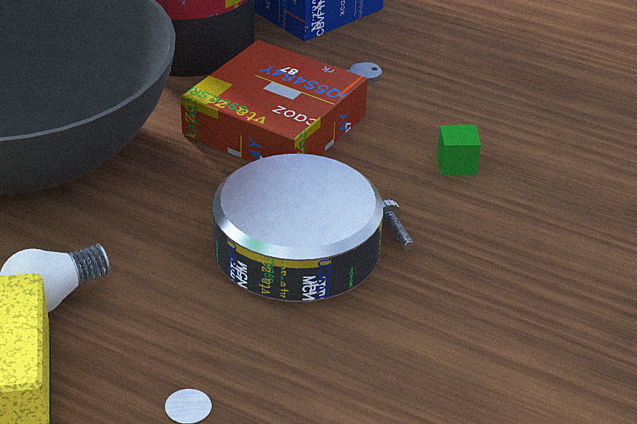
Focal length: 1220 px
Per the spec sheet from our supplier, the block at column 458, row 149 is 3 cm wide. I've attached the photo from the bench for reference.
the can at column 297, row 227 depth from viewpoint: 76 cm.
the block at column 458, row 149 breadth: 3 cm.
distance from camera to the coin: 70 cm.
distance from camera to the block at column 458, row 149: 86 cm.
